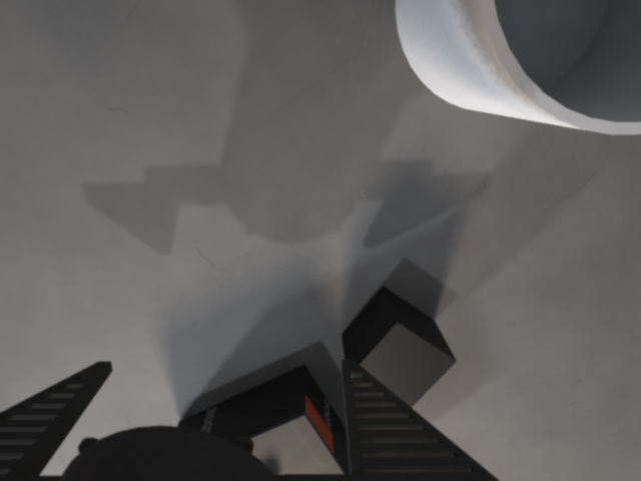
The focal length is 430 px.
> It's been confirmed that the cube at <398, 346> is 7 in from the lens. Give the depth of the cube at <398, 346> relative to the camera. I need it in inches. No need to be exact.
Depth: 7 in.
